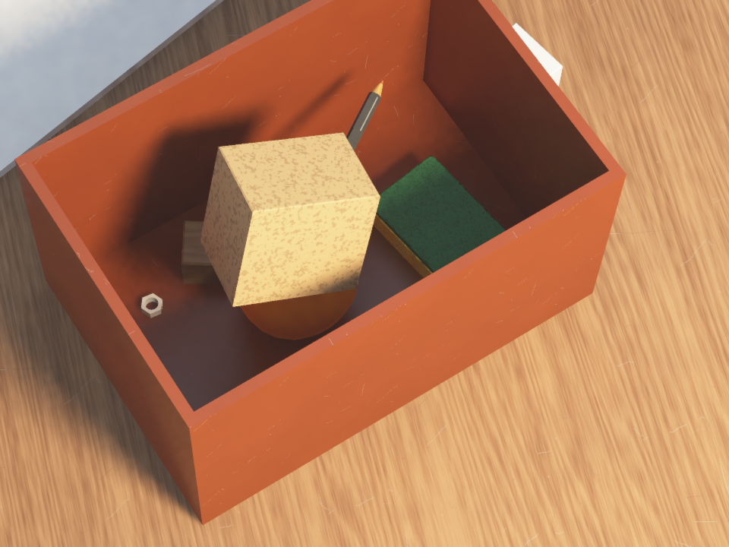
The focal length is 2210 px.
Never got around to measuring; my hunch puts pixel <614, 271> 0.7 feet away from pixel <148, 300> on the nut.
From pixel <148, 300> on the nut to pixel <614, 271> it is 1 foot.
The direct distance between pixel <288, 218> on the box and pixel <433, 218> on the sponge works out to 0.6 feet.
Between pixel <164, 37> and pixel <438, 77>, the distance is 0.6 feet.
